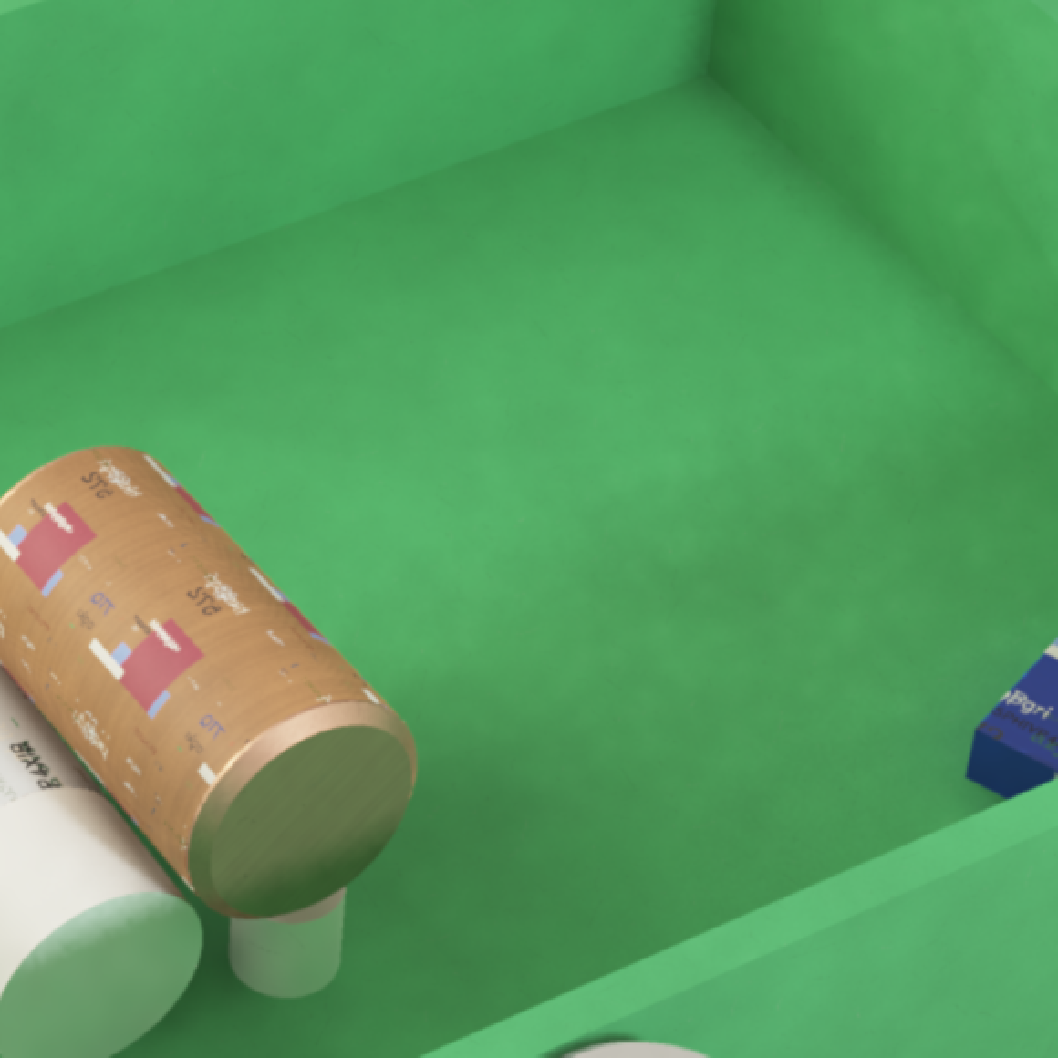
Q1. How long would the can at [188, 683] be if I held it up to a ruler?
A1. 13.3 centimeters.

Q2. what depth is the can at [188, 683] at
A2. 111.8 centimeters.

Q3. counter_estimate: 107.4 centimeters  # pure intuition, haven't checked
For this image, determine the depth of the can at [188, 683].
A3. 111.8 centimeters.

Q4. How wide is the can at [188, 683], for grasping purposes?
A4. 6.4 centimeters.

